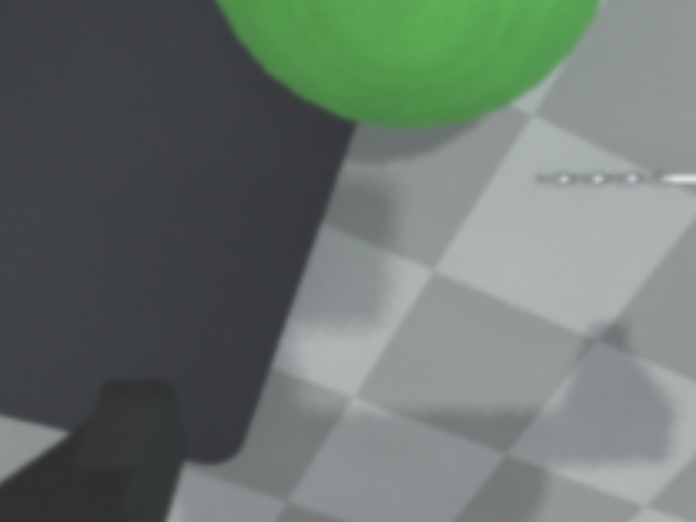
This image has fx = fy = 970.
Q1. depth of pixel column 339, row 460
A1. approximately 28 cm

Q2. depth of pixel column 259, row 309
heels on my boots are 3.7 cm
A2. approximately 24.9 cm

